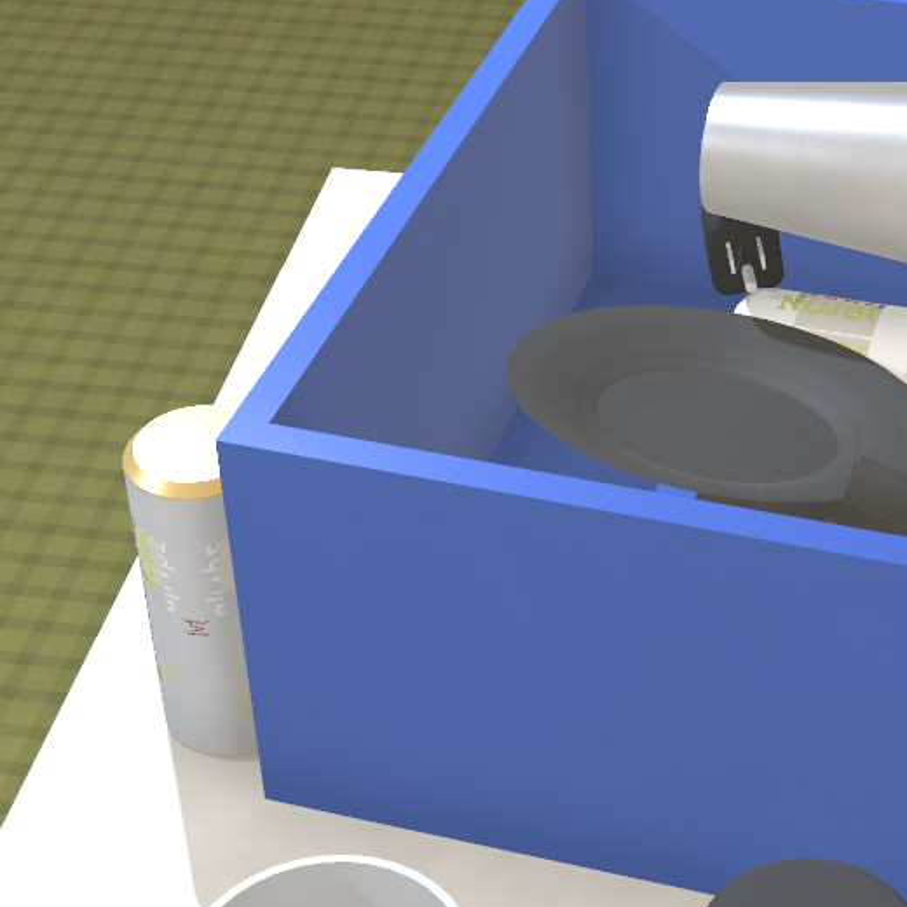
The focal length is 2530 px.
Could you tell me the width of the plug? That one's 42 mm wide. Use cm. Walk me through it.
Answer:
Actual size = 4.2 cm (from the question)
There's nothing to calculate: the width is 4.2 cm.
